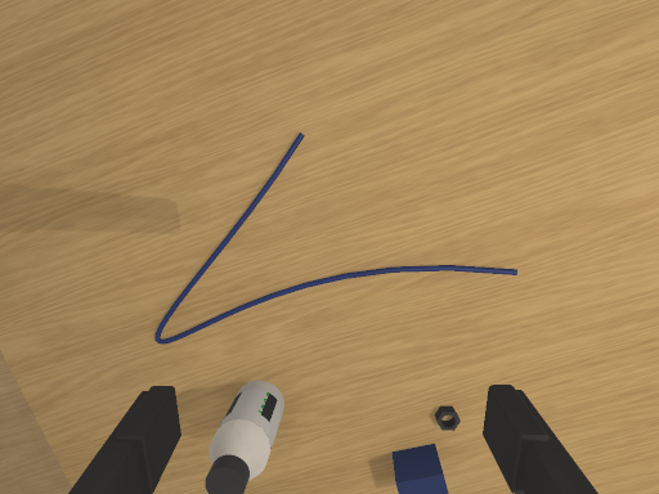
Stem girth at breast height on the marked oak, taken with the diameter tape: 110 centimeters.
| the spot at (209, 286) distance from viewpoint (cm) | 37.2 |
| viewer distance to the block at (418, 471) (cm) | 35.7 |
